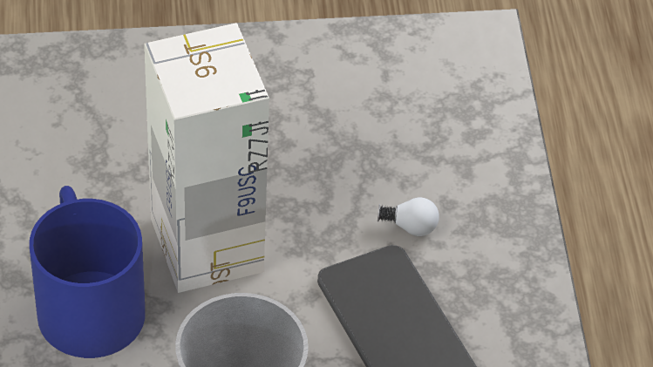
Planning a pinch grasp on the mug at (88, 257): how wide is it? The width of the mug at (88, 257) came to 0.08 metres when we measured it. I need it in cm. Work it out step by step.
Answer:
Physical span ≈ 8.0 cm (from the question)
No estimate is needed, so the answer is 8.0 cm.
